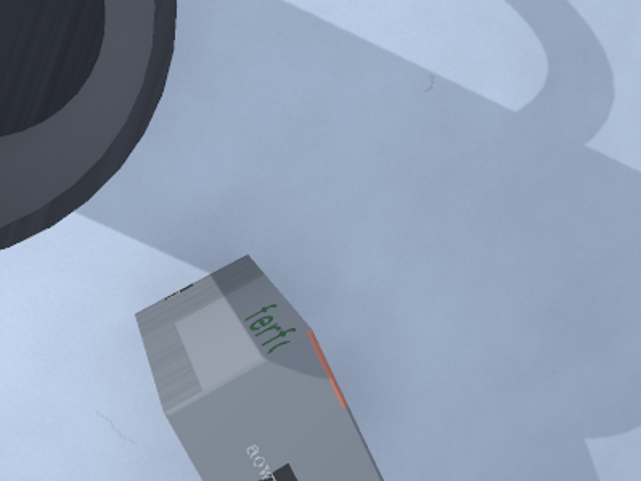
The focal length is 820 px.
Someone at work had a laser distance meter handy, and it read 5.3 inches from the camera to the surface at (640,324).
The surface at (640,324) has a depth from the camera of 5.3 inches.
